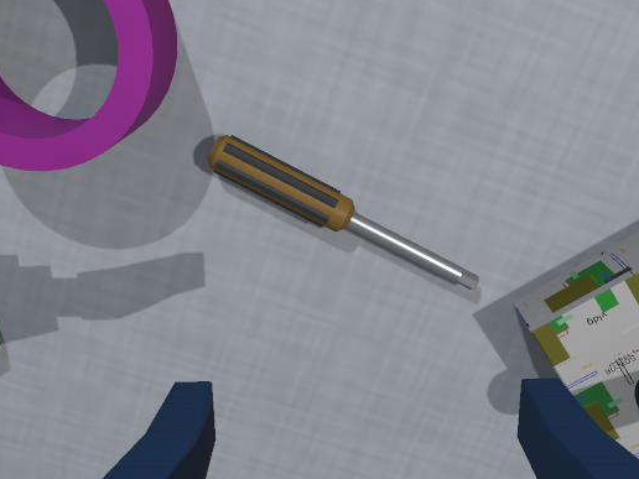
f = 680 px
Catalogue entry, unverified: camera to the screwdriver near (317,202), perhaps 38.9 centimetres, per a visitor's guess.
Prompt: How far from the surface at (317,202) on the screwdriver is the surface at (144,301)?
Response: 11.1 centimetres.

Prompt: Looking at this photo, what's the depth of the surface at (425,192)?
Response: 33.9 centimetres.

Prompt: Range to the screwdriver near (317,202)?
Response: 32.2 centimetres.

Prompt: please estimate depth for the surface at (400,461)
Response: 39.3 centimetres.

